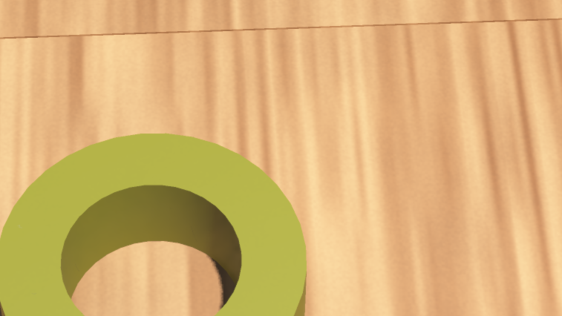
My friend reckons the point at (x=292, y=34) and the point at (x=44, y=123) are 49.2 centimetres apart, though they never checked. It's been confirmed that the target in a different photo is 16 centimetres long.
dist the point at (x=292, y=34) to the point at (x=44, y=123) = 5.4 centimetres
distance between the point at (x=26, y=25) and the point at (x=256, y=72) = 4.8 centimetres
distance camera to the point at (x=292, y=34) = 41.9 centimetres
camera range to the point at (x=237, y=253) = 37.4 centimetres
